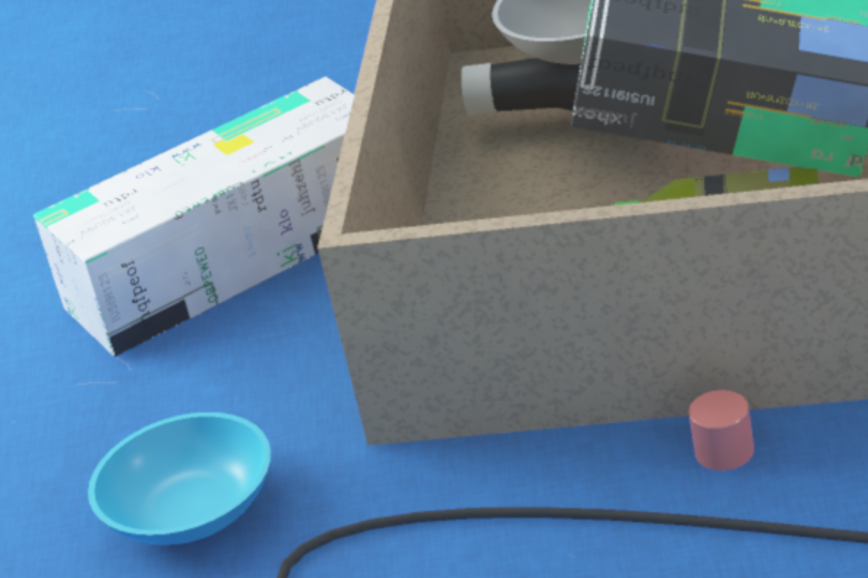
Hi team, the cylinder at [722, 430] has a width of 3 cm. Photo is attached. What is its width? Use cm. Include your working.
Real span = 3.0 cm (as stated)
Answer: 3.0 cm
